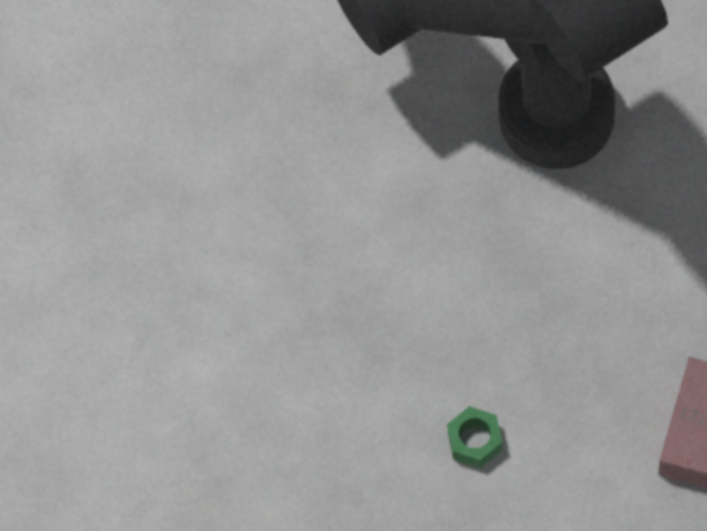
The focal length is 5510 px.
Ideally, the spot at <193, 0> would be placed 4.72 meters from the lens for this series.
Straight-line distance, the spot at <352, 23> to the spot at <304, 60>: 0.12 meters.
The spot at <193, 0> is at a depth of 3.62 meters.
